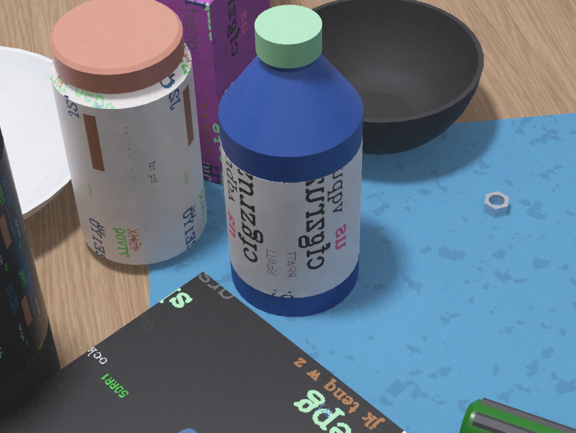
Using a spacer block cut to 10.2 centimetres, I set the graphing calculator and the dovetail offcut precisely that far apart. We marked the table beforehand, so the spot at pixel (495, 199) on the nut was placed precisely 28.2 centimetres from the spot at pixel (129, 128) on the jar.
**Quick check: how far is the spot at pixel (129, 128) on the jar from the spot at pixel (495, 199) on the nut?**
28.2 centimetres

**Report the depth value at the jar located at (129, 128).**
72.4 centimetres

